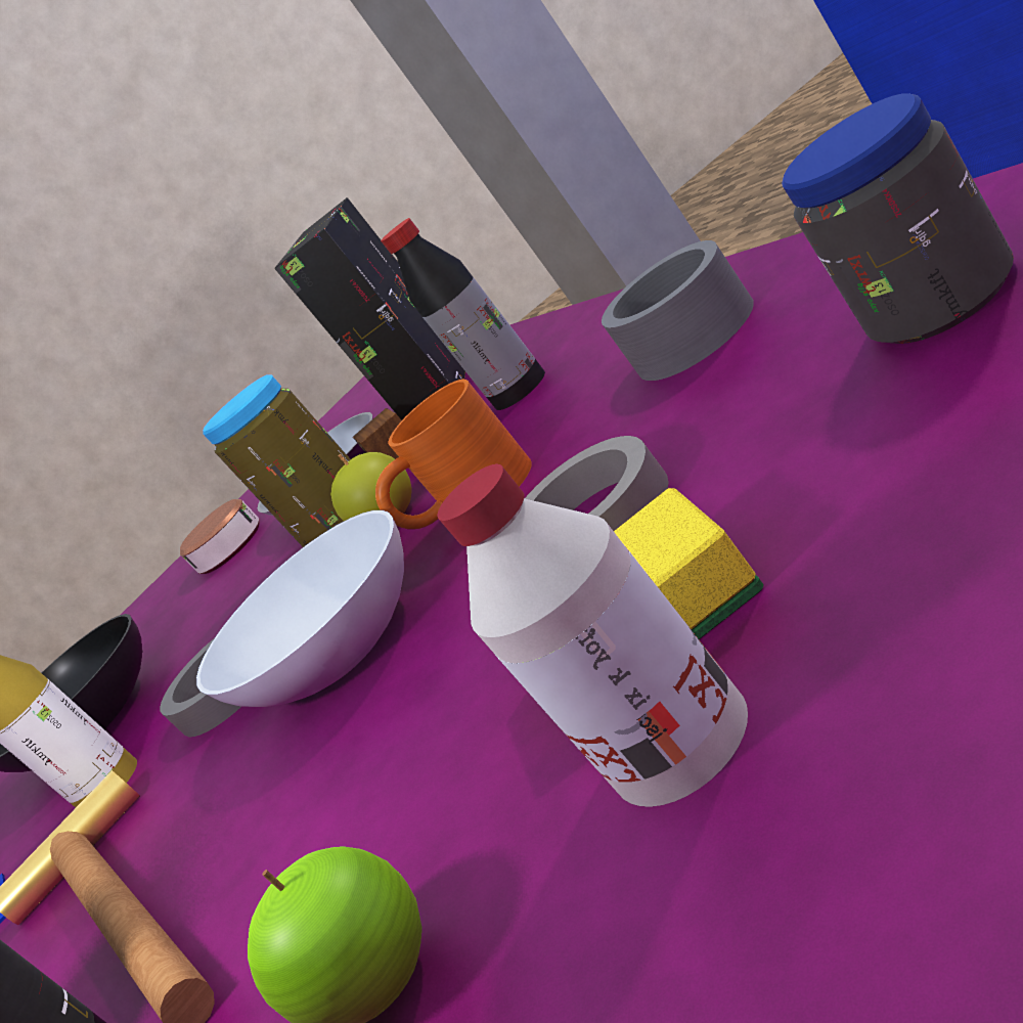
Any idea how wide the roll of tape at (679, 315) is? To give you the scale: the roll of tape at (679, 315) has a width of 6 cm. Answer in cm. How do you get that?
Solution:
True size = 6.0 cm (as stated)
No estimate is needed, so the answer is 6.0 cm.
